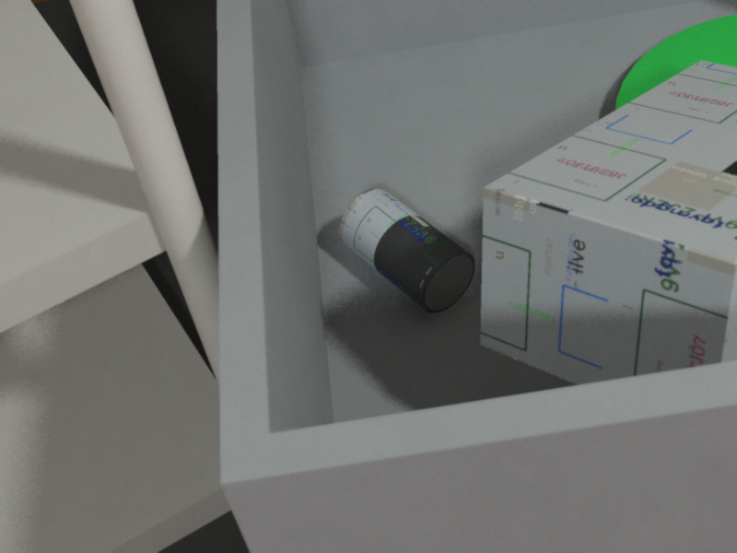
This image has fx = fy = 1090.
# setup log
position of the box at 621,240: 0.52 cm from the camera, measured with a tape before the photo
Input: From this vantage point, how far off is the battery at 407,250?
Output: approx. 49.7 cm
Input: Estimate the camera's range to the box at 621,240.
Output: It looks closer to 35.2 cm, so I'd double-check that 0.52 cm.
